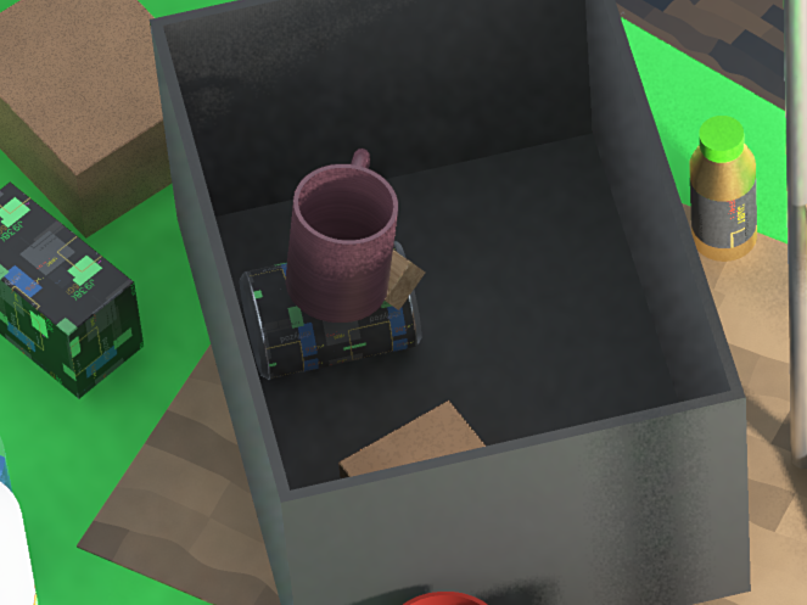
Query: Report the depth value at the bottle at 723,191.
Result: Maybe 4.41 meters.
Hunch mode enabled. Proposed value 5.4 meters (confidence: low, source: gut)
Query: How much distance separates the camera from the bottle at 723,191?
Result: 4.41 meters, roughly.
